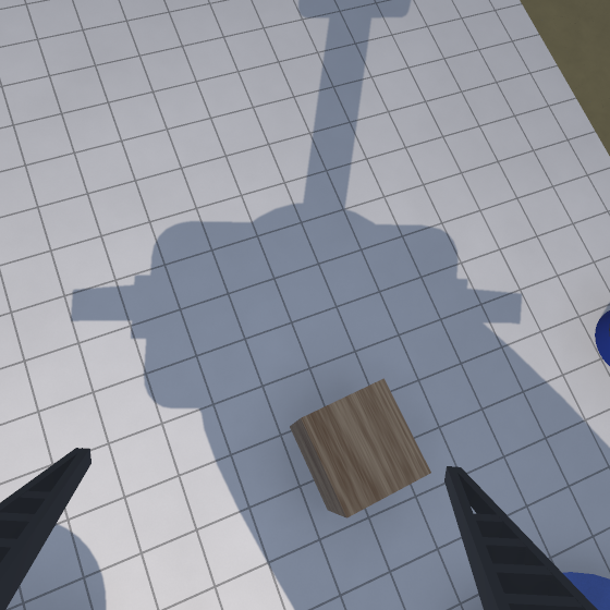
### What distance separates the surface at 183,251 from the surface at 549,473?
roughly 0.269 metres

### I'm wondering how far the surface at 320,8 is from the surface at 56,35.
roughly 0.194 metres

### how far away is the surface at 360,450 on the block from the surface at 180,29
roughly 0.323 metres

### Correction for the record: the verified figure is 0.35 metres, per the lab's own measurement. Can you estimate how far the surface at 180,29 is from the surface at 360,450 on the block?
0.35 metres

